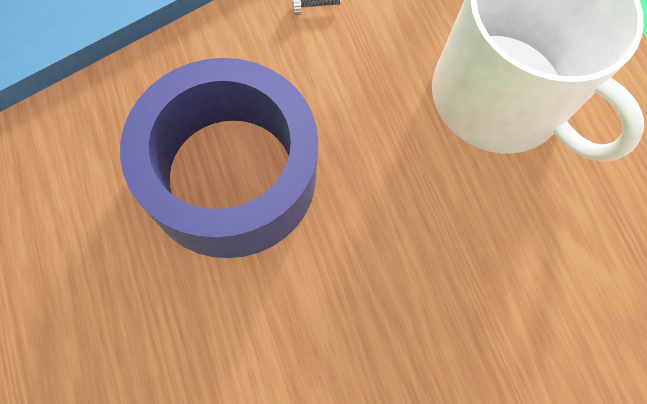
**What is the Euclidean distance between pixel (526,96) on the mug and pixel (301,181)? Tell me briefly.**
Looks like 127mm.

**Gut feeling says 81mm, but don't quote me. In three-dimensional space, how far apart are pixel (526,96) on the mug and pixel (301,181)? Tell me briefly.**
Approximately 127mm.

